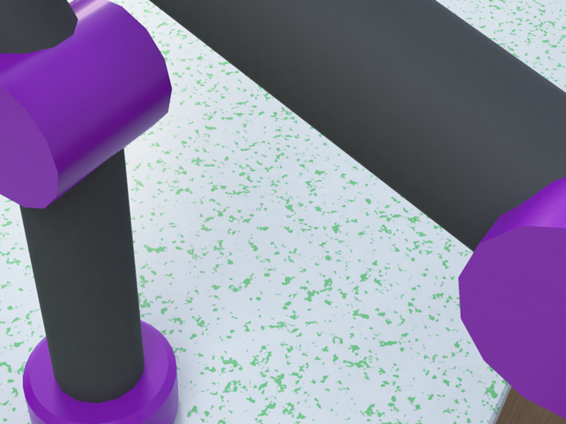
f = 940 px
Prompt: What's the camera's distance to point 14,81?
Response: 31.5 cm.

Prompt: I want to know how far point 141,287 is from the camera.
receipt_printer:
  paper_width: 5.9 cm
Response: 54.9 cm.

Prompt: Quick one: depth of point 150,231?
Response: 58.3 cm.

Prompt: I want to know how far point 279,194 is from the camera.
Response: 61.4 cm.

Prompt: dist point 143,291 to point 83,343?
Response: 13.1 cm.

